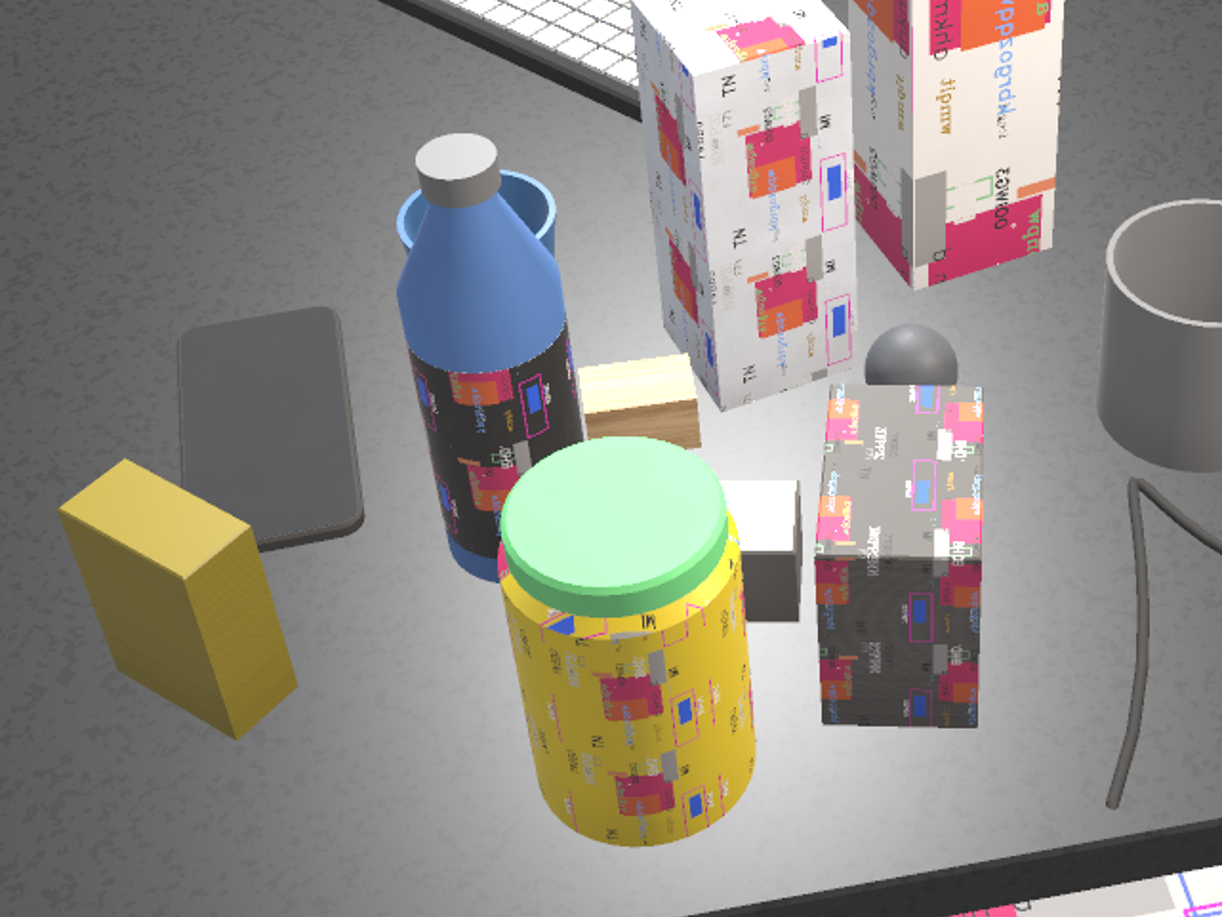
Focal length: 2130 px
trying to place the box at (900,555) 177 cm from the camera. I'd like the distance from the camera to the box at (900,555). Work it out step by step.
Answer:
Real size ~ 6.1 cm
Opposite edges: (814, 554), (980, 557)
Size in the image = sqrt((980 - 814)**2 + (557 - 554)**2) = 166 px
Distance from the camera = focal length * real size / size in the image = 2130 * 6.1 / 166 = 78.3 cm
